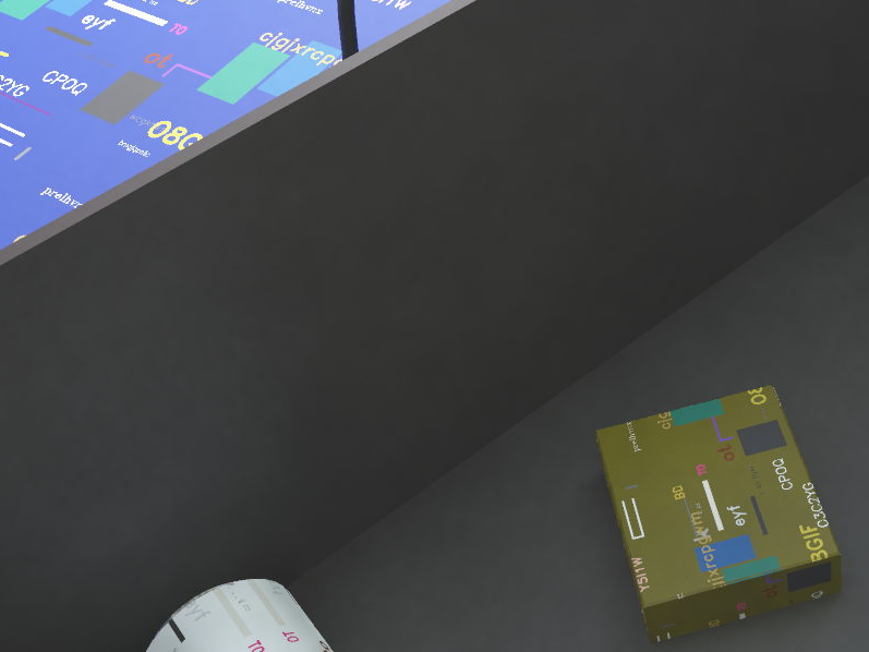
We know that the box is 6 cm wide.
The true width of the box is 6 cm.
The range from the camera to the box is 44 cm.
